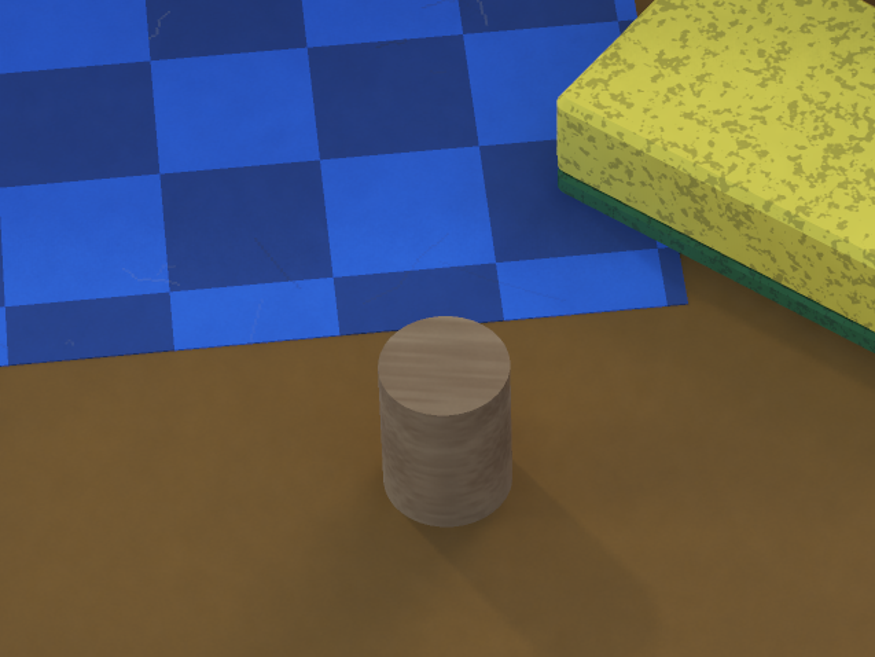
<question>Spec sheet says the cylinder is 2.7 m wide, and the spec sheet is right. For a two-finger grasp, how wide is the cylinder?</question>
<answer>Roughly 2.7 centimeters. The 2.7 m figure must have the wrong number or unit.</answer>
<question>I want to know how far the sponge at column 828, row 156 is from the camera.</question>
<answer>112 centimeters</answer>
